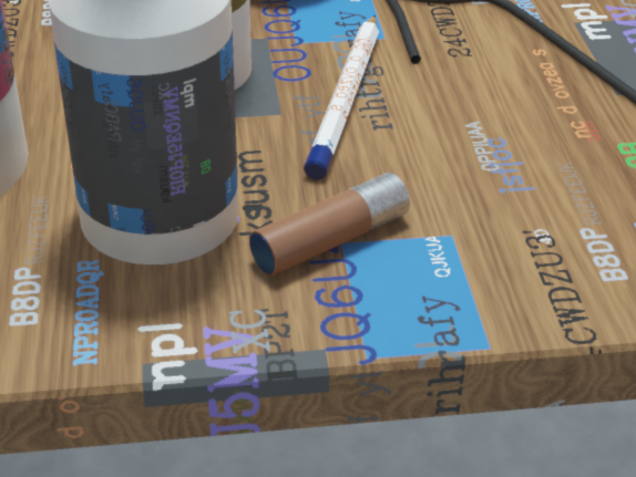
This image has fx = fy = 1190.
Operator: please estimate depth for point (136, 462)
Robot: 1.488 meters.
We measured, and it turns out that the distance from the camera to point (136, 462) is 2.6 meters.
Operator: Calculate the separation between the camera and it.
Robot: 2.6 meters.
